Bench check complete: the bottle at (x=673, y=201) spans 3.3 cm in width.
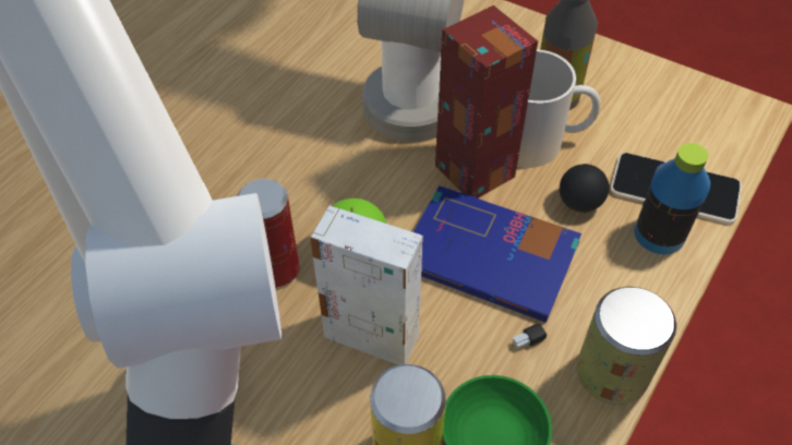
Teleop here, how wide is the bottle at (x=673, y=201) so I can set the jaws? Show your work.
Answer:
True size ≈ 3.3 cm (given)
No estimate is needed, so the answer is 3.3 cm.
